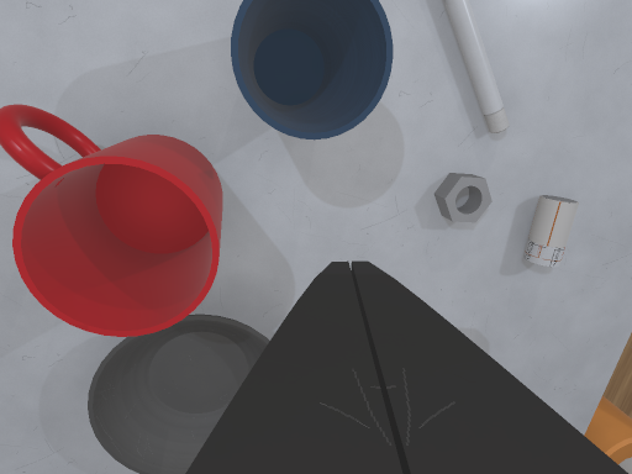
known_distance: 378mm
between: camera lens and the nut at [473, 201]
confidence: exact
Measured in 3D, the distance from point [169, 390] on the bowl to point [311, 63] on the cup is 310mm.
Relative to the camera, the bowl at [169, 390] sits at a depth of 384mm.
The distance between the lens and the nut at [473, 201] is 378mm.
